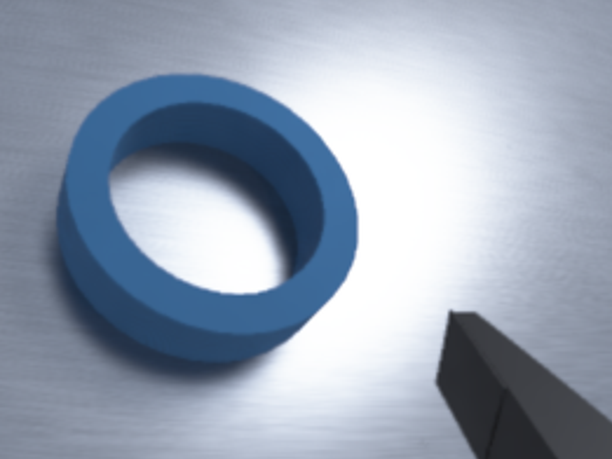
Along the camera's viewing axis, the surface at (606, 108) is 428 mm out.
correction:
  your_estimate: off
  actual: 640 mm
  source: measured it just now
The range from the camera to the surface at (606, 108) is 640 mm.
